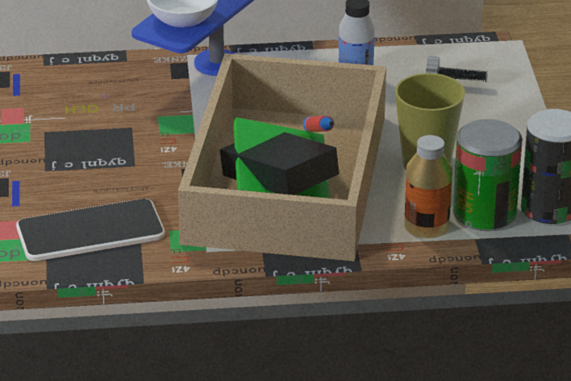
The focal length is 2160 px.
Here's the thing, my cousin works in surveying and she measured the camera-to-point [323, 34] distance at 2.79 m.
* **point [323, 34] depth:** 2.79 m
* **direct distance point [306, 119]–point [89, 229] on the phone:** 0.27 m
